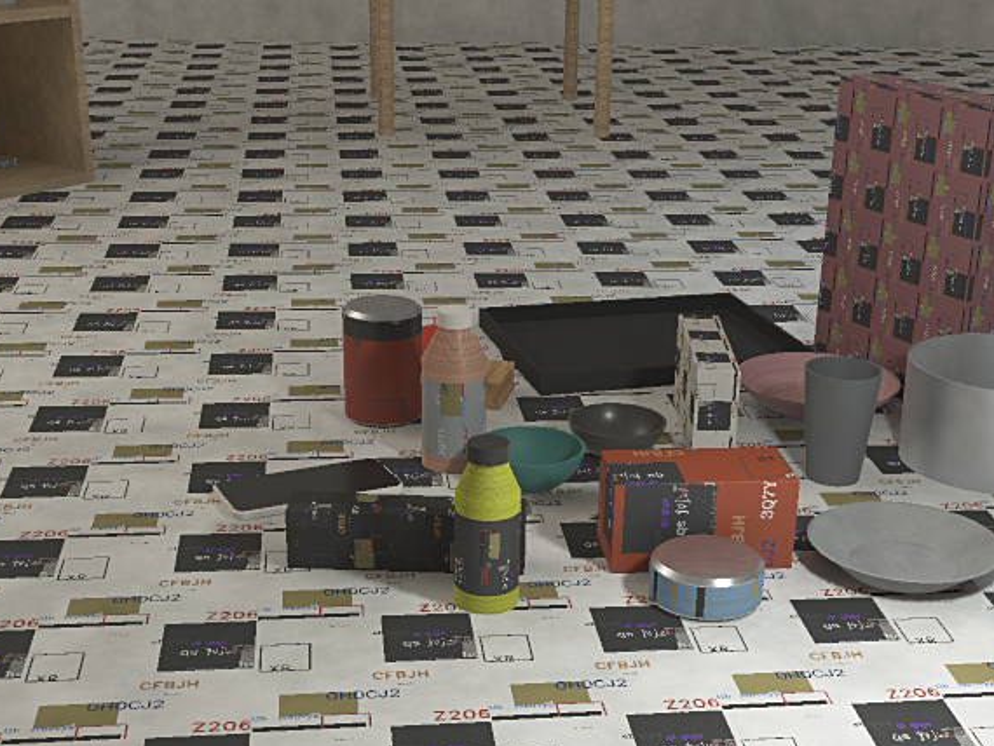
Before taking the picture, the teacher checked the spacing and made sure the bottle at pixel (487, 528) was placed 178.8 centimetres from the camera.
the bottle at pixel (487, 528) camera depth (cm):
178.8
